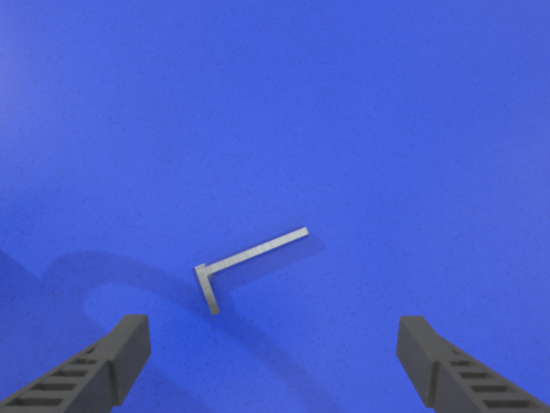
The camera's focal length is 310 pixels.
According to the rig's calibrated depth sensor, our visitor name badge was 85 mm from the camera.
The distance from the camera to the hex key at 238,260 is 157 mm.
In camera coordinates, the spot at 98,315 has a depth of 146 mm.
